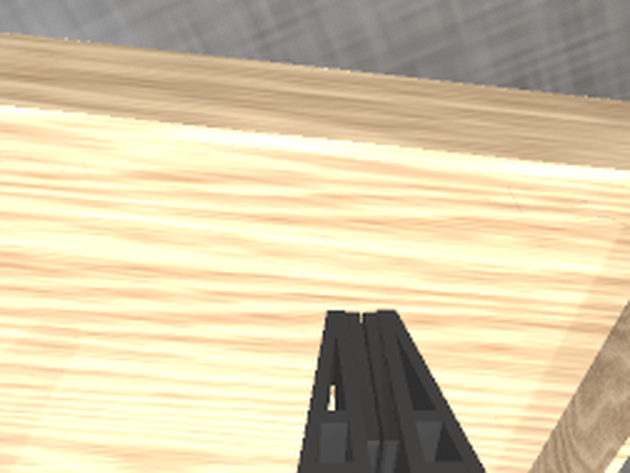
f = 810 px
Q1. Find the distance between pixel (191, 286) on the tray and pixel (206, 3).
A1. As the crow flies, pixel (191, 286) on the tray to pixel (206, 3) is 103 millimeters.

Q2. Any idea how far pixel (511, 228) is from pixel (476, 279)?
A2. Taking depth into account, pixel (511, 228) and pixel (476, 279) are 24 millimeters apart.

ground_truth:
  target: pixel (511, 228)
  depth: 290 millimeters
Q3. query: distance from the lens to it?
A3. The distance between the lens and pixel (511, 228) is 290 millimeters.

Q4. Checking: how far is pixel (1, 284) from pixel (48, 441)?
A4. The distance from pixel (1, 284) to pixel (48, 441) is 95 millimeters.

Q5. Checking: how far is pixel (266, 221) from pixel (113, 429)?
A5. In the real scene, pixel (266, 221) and pixel (113, 429) are separated by 133 millimeters, point to point.

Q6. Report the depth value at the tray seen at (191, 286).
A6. Along the camera's viewing axis, the tray seen at (191, 286) is 297 millimeters out.

